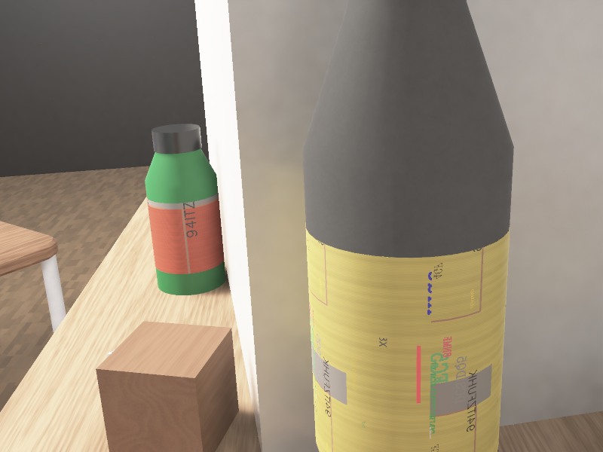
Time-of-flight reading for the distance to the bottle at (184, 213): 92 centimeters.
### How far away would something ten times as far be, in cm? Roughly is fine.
That would be 920 centimeters.

